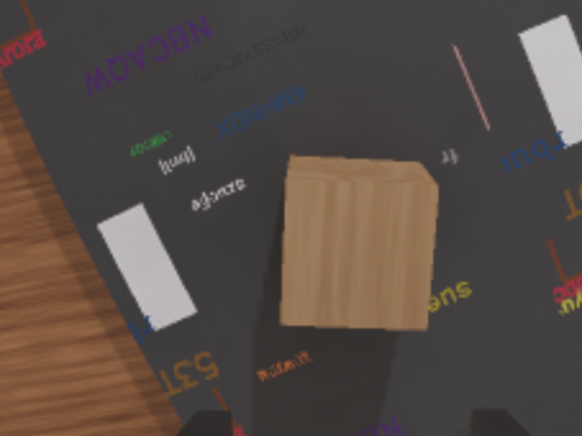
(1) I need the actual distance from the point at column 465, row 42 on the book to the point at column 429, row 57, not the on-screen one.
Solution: 0.8 centimetres
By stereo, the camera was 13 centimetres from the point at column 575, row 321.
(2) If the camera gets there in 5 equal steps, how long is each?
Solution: 2.6 centimetres
